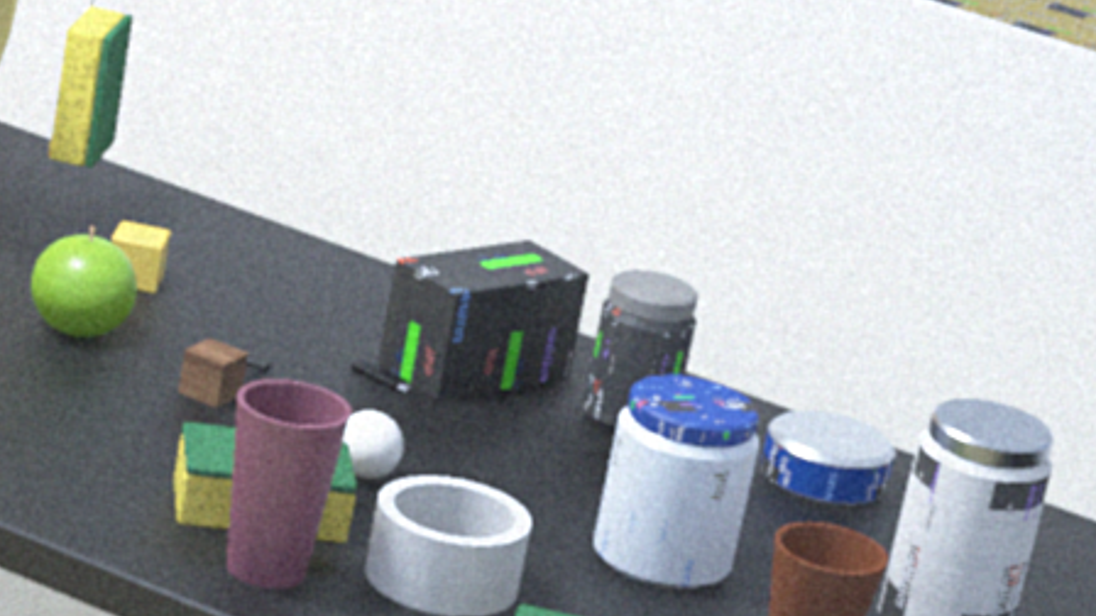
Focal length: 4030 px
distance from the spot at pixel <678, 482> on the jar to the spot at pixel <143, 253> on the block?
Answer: 0.5 m.
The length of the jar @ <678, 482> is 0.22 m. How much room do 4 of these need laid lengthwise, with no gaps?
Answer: 0.88 m.
